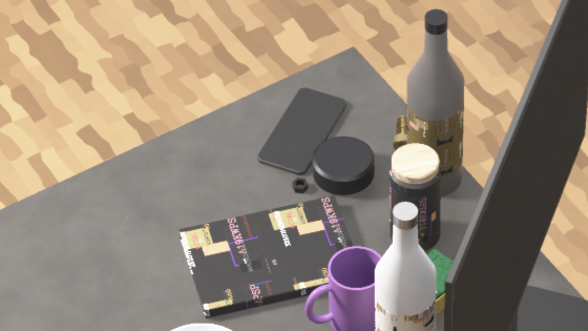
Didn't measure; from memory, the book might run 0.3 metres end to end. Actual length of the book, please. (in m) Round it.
0.2 metres
